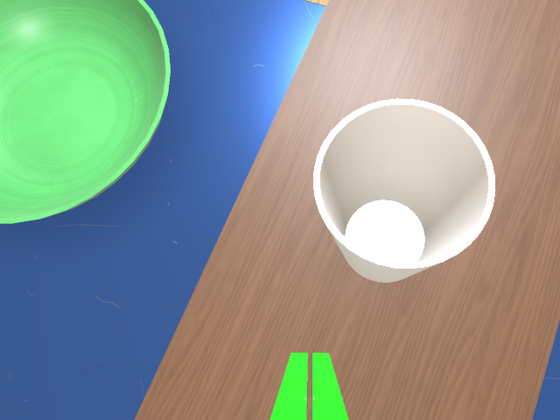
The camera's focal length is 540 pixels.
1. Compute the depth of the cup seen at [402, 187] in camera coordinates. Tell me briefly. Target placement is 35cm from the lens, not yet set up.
The cup seen at [402, 187] sits 32.6cm from the camera.
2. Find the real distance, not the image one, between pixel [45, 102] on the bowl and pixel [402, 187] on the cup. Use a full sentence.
In the real scene, pixel [45, 102] on the bowl and pixel [402, 187] on the cup are separated by 26.4cm, point to point.
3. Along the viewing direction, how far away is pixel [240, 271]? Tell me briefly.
Pixel [240, 271] is at a depth of 34.9cm.
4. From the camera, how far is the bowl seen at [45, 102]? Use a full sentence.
The distance from the camera to the bowl seen at [45, 102] is 39.8cm.
